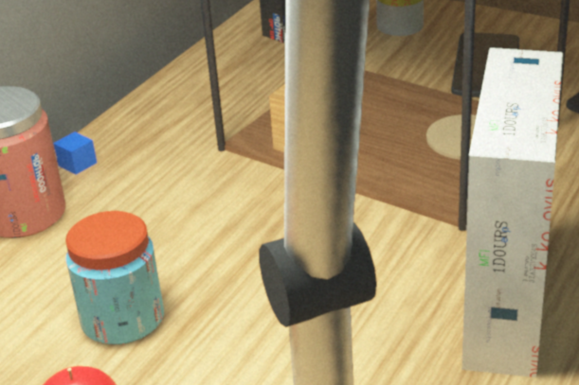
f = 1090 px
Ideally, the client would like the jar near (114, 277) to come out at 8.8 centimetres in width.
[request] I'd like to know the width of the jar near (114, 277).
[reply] Measured across, the jar near (114, 277) comes to 6.7 centimetres.
